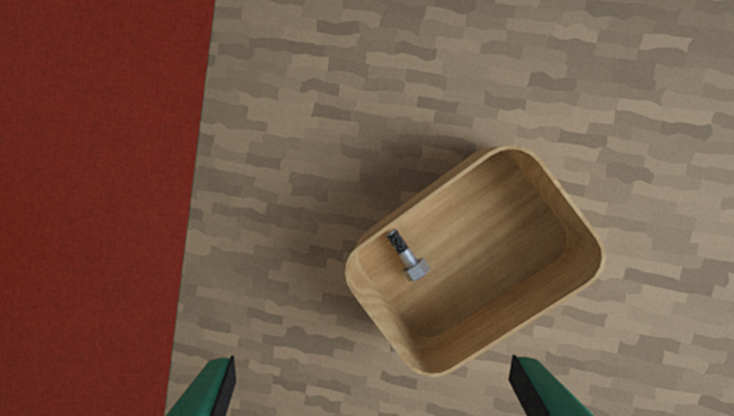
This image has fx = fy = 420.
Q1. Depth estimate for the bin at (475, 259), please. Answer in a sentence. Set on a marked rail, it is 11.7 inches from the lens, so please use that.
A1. Along the camera's viewing axis, the bin at (475, 259) is 11.7 inches out.

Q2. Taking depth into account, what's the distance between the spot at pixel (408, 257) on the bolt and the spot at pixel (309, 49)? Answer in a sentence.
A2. The distance from the spot at pixel (408, 257) on the bolt to the spot at pixel (309, 49) is 6.4 inches.

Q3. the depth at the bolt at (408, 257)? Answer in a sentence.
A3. The bolt at (408, 257) has a depth from the camera of 11.4 inches.

